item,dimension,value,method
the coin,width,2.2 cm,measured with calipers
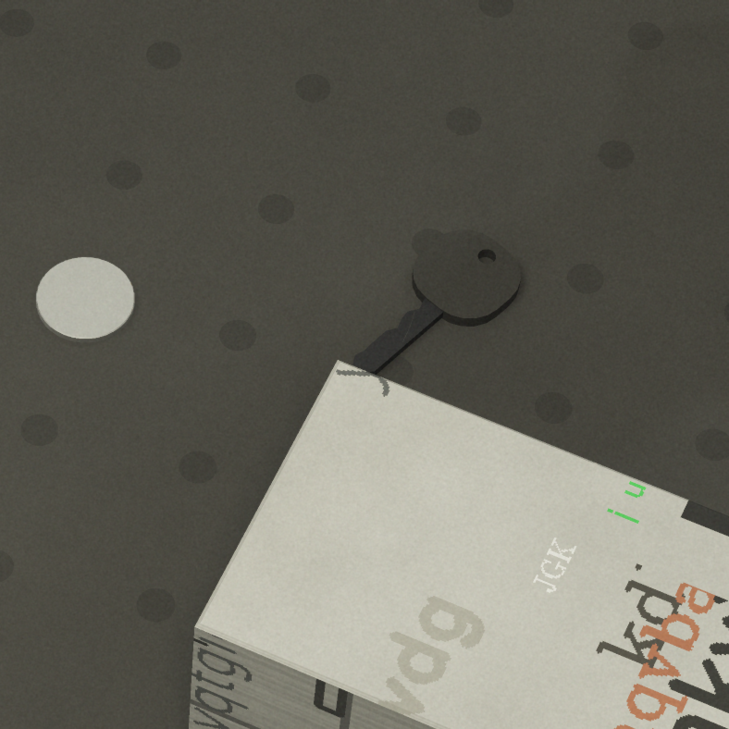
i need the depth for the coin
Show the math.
Physical size ≈ 2.2 cm (given)
Endpoints: (36, 300), (134, 300)
Apparent size = 134 - 36 = 98 px
Focal length ≈ 3920 px
Depth = focal length · physical size / apparent size = 3920 · 2.2 / 98 = 88.0 cm
